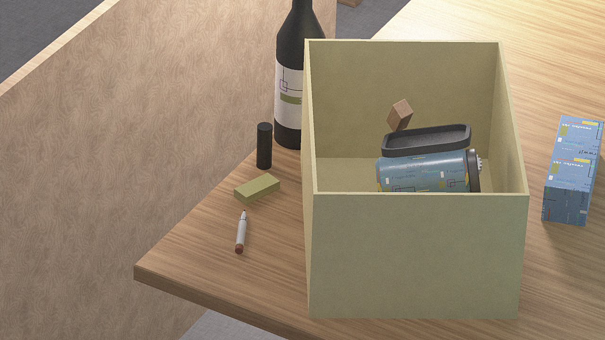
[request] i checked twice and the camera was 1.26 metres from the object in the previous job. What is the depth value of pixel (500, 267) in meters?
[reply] 3.42 metres
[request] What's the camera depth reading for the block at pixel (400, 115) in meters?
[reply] 3.54 metres
